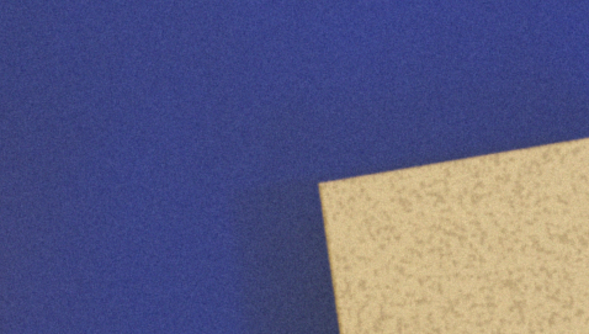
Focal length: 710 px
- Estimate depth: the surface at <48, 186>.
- Maybe 9.7 inches.
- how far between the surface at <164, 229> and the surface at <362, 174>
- About 2.6 inches apart.
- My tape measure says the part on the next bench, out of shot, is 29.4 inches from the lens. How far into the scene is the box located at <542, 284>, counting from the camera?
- That's 7.2 inches.
